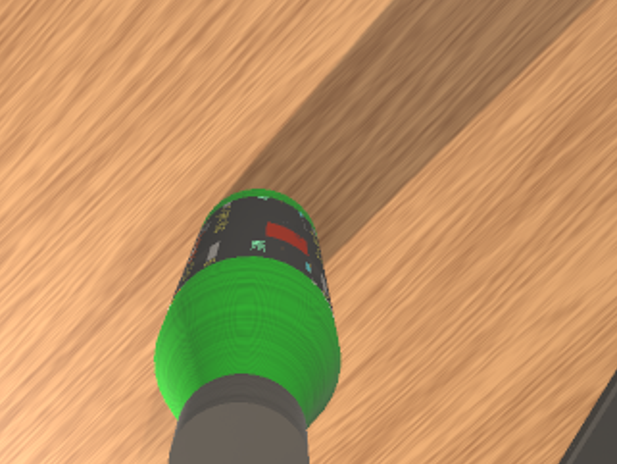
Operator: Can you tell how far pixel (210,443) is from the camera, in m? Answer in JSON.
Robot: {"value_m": 0.152}
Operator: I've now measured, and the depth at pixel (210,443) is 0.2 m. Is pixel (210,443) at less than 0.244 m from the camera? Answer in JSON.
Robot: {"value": true}
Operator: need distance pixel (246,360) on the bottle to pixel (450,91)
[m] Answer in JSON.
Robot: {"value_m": 0.227}
